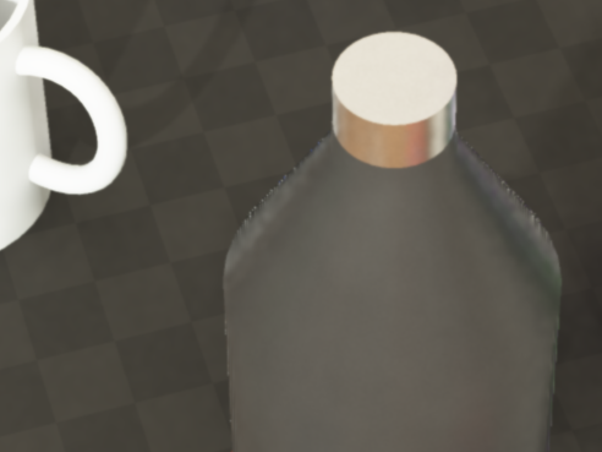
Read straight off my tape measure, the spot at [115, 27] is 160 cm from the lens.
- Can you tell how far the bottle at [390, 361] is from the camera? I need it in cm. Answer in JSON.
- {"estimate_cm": 105.5}
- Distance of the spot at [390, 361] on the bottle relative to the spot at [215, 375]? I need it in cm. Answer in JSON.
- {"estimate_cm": 41.3}
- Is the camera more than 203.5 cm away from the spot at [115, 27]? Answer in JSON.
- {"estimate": false}
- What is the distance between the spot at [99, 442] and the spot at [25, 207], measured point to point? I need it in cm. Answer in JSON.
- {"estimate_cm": 13.2}
